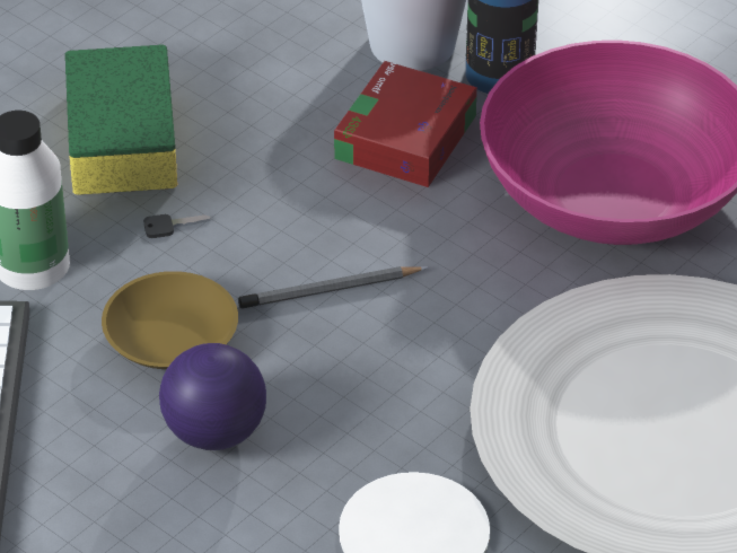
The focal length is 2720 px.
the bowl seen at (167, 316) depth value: 178cm.
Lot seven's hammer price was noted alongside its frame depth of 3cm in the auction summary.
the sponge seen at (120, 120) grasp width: 7cm.
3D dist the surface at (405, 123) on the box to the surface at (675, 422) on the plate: 31cm.
